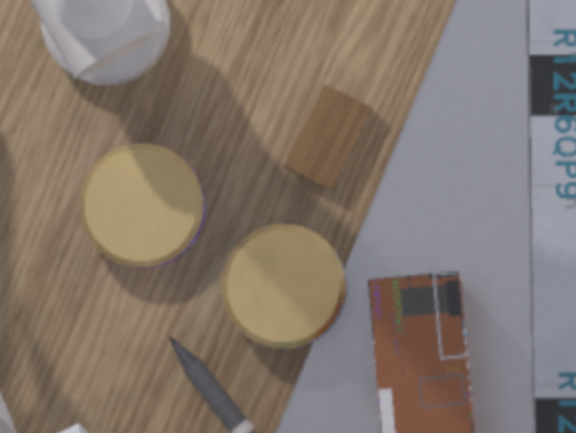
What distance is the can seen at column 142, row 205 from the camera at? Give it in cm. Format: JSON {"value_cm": 316}
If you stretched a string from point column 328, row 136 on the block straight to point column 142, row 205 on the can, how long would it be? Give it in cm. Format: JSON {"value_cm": 14}
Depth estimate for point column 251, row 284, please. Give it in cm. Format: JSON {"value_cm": 316}
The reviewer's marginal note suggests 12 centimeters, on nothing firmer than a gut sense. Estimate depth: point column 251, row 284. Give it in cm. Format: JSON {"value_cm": 316}
